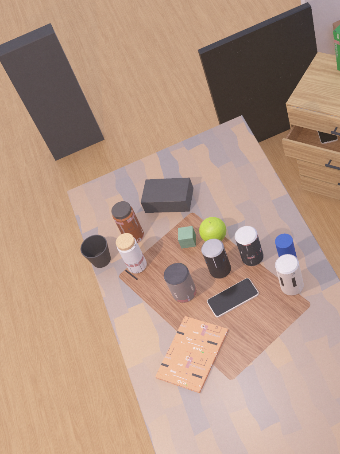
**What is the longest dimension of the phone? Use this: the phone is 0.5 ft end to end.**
0.5 ft

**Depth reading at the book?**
about 7.9 ft

